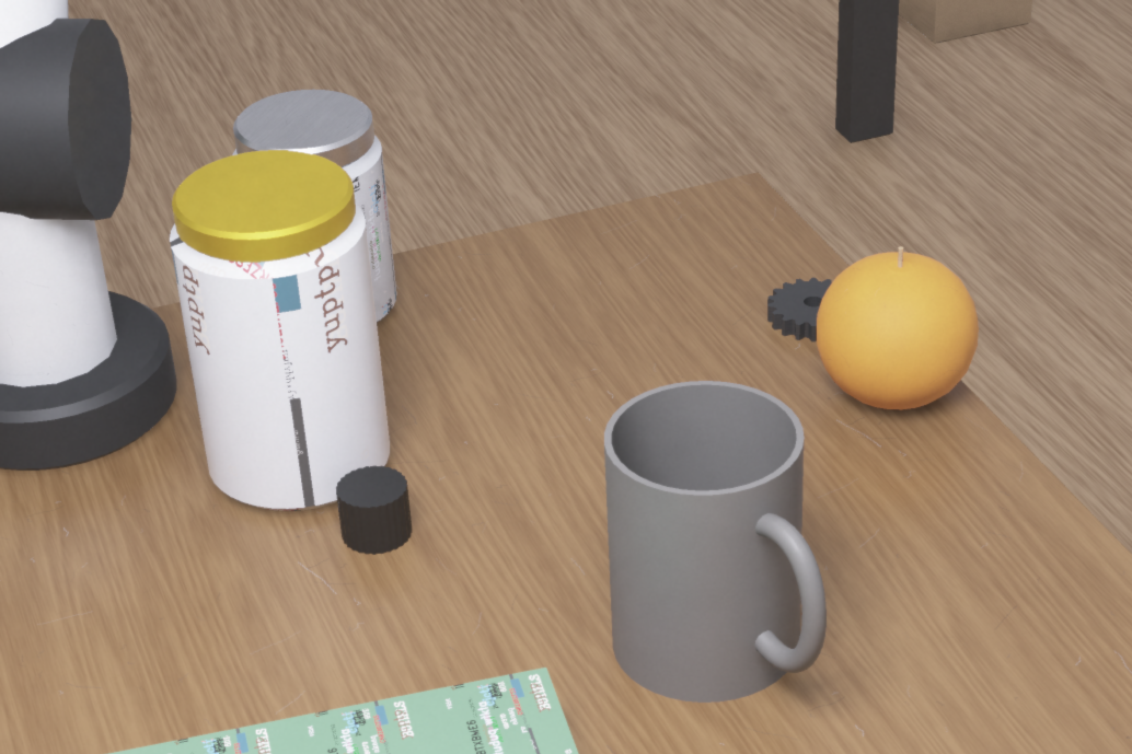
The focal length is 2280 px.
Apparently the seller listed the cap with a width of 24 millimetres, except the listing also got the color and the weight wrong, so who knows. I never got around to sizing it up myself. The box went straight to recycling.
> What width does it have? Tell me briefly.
My estimate is 31 millimetres.
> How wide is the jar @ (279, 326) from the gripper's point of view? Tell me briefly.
It measures about 86 millimetres.
